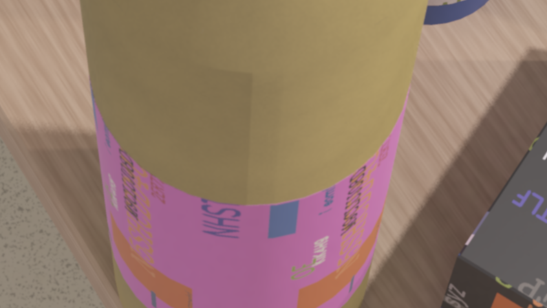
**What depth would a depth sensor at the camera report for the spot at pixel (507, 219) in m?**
0.593m

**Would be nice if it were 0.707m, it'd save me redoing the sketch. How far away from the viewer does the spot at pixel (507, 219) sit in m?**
0.593m

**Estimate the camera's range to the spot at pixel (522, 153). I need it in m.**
0.683m

